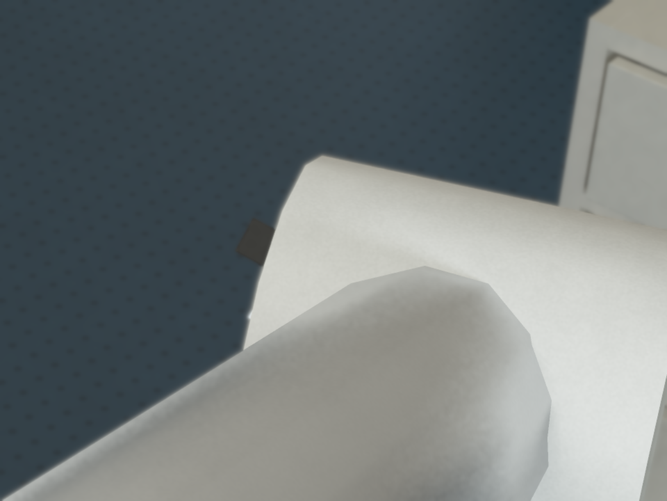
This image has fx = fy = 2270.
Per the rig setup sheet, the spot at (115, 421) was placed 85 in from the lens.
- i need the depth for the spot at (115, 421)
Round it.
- 85 in
